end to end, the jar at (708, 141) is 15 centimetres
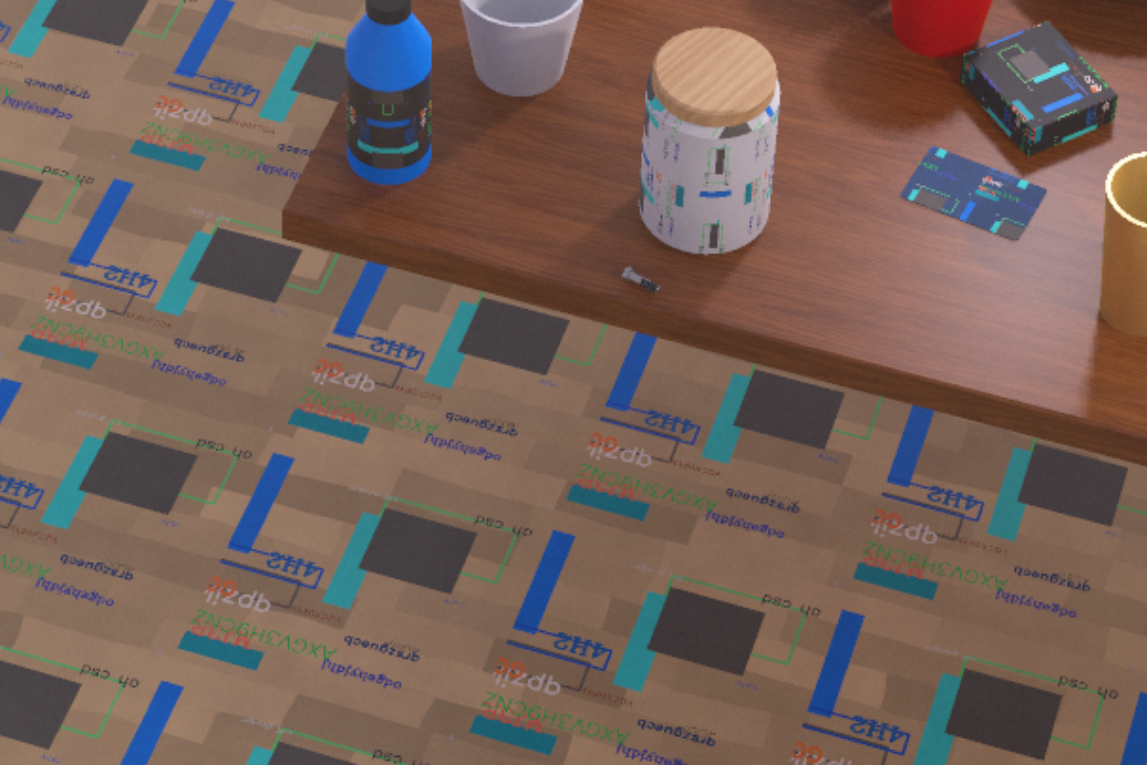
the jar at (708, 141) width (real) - 8 centimetres.
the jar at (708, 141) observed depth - 248 centimetres.
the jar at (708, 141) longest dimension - 15 centimetres.
